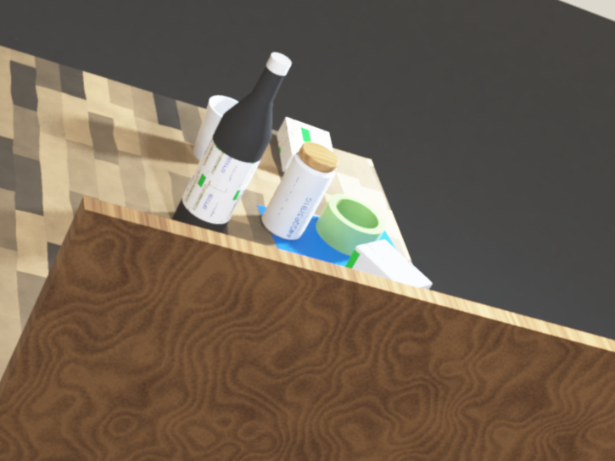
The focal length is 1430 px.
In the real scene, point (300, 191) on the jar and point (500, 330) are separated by 0.81 meters, point to point.
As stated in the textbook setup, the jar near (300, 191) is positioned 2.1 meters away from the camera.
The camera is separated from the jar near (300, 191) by 2.1 meters.
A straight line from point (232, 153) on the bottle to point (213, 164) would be 0.04 meters long.
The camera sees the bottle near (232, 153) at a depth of 1.96 meters.
